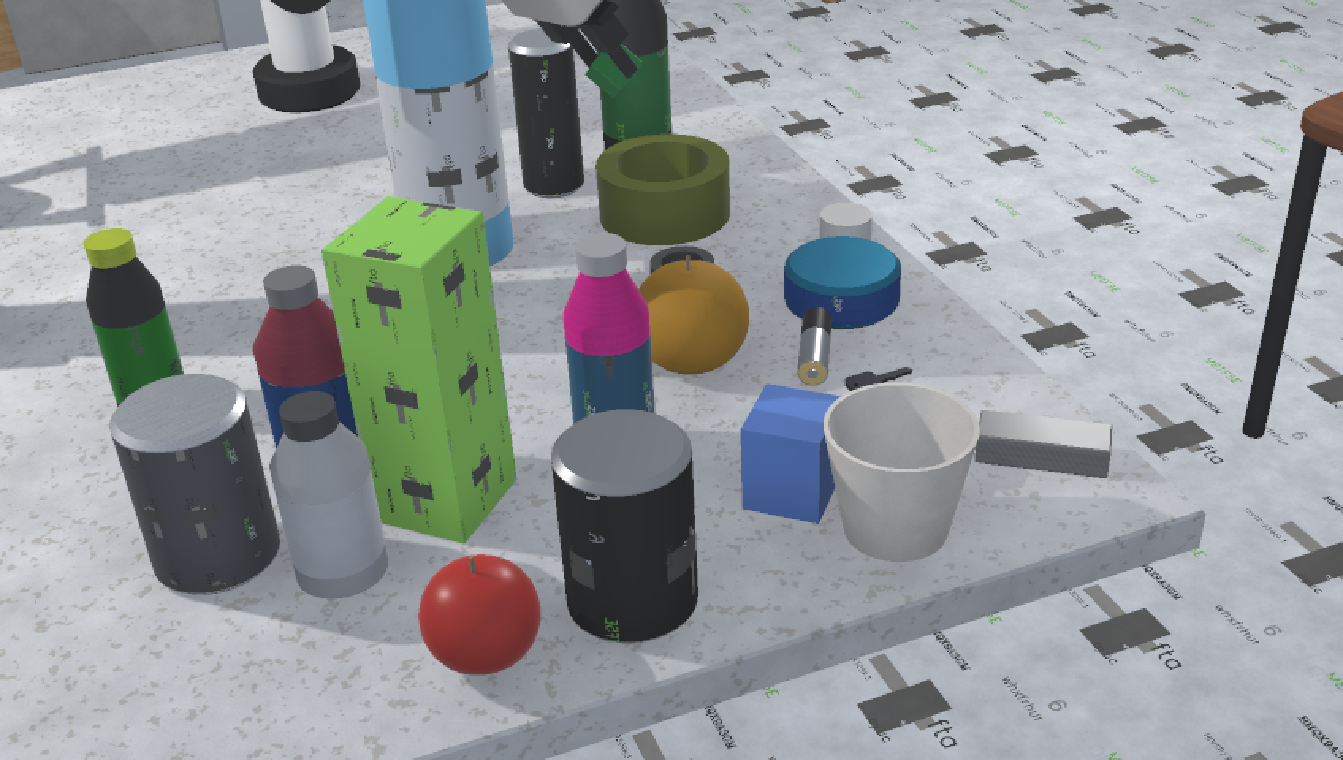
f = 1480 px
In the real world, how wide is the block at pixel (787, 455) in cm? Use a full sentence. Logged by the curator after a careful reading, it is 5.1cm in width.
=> Measured across, the block at pixel (787, 455) comes to 5.1 cm.
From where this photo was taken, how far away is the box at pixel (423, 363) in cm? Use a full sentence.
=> The camera sees the box at pixel (423, 363) at a depth of 80.8 cm.
